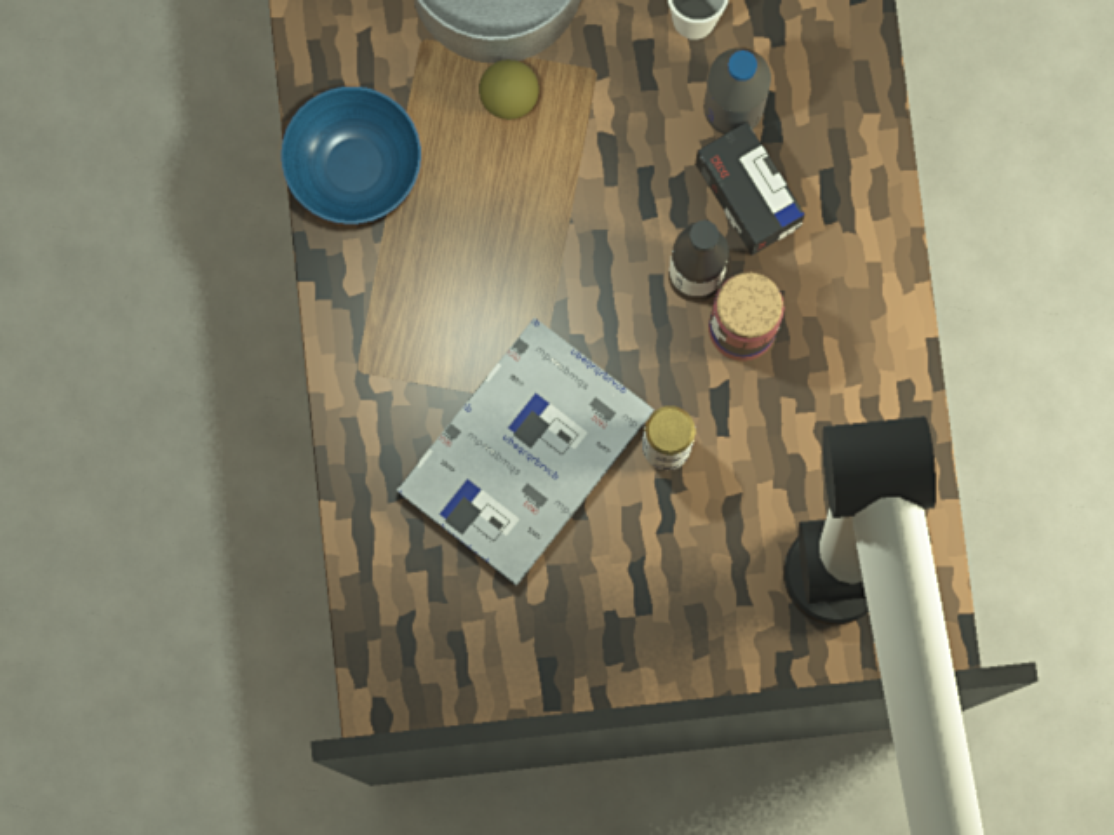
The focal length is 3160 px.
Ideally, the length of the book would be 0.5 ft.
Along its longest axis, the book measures 0.8 ft.
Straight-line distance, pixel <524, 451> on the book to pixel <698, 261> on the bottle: 1 ft.
